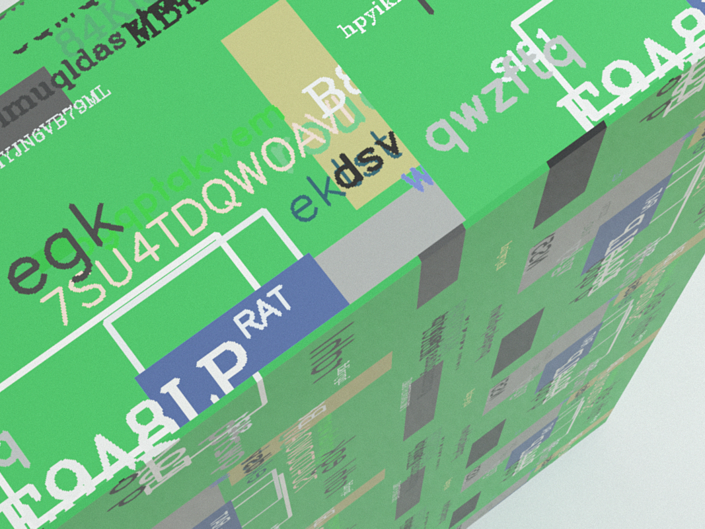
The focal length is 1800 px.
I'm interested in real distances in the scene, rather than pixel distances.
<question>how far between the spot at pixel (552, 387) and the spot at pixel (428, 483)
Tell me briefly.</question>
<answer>I'd say 3.3 centimeters.</answer>
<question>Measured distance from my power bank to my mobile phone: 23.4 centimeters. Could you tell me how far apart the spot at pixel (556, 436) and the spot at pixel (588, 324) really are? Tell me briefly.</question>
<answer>Estimated: 12.3 centimeters.</answer>
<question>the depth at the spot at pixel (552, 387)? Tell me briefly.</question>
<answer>The spot at pixel (552, 387) sits about 37.8 centimeters away.</answer>
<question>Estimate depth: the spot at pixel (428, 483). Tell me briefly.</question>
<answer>37.5 centimeters from the camera.</answer>
